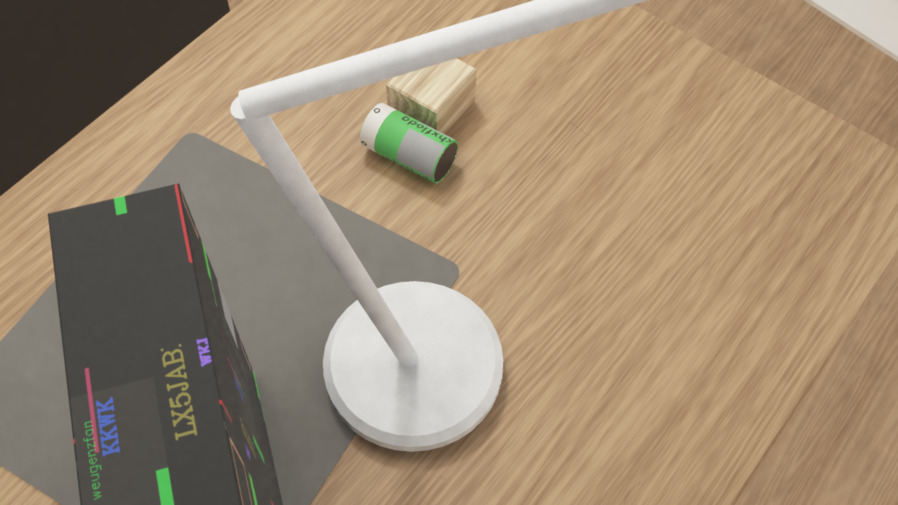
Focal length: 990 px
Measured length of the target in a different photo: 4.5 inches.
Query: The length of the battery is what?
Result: 2.6 inches
